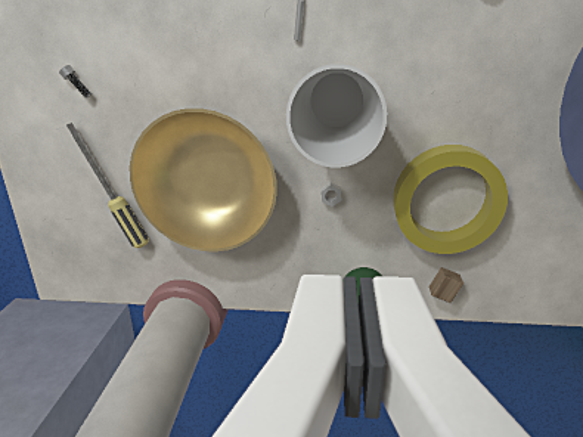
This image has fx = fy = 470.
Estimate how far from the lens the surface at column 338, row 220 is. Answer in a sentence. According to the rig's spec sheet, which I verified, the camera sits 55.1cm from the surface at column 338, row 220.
It's 55.1cm.
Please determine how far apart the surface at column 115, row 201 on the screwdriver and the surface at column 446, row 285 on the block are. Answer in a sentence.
I get 39.7cm.
